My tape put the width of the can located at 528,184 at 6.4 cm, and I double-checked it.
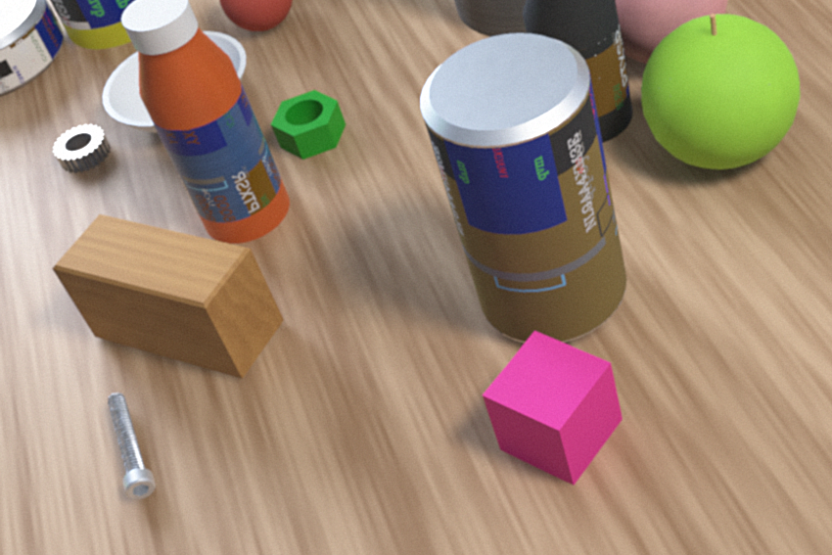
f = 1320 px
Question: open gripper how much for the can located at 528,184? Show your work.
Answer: True size ≈ 6.4 cm (as stated)
There's nothing to calculate: the width is 6.4 cm.
